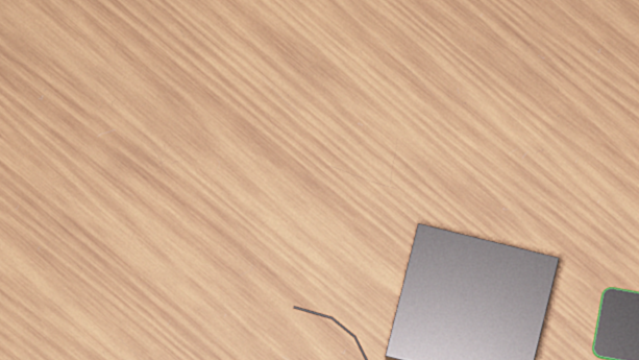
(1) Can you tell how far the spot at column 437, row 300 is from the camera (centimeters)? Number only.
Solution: 529
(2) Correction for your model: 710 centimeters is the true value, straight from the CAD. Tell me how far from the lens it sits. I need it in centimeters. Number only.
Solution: 710
